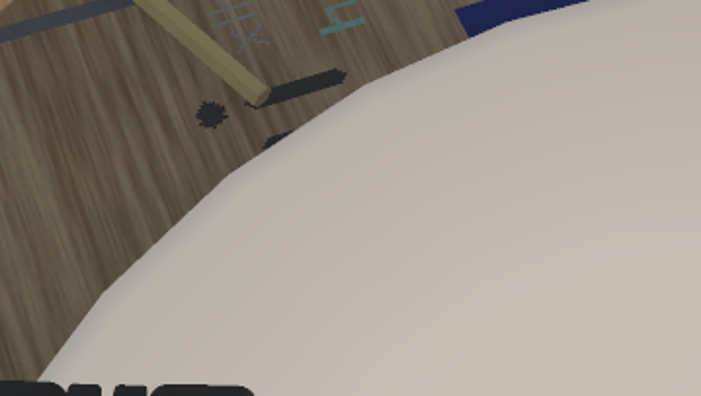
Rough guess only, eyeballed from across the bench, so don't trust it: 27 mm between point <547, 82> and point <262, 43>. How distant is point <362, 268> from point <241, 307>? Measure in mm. 17 mm
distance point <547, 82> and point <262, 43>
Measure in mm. 47 mm
